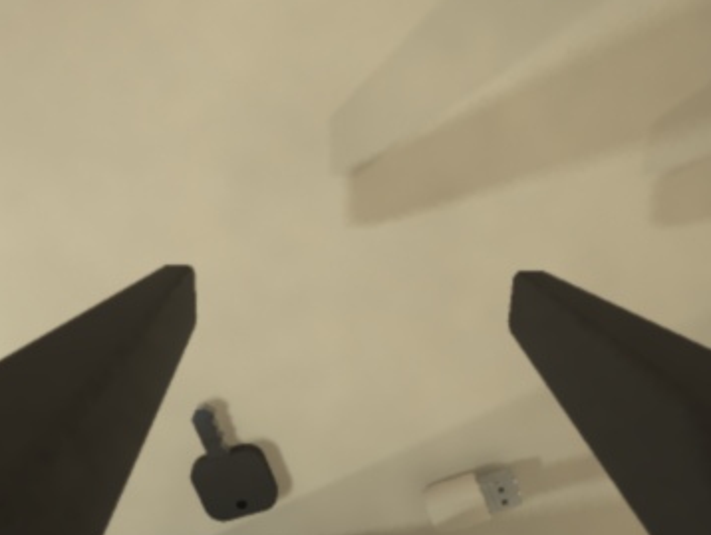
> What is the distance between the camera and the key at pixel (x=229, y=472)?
approx. 176 millimetres
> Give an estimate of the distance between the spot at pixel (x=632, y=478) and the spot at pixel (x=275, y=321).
approx. 101 millimetres
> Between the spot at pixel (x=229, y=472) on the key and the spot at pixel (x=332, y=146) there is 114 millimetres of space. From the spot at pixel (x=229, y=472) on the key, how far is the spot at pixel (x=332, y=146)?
114 millimetres
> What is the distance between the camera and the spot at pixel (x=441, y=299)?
approx. 160 millimetres
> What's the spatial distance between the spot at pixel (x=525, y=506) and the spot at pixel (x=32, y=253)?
approx. 185 millimetres
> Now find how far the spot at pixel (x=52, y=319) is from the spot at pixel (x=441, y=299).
approx. 121 millimetres
